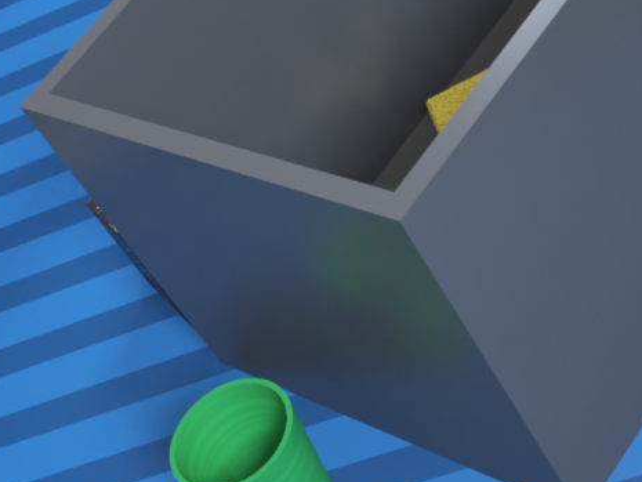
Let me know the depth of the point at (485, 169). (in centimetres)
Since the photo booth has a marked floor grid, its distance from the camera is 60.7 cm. 60.7 centimeters, going by the figure you gave.
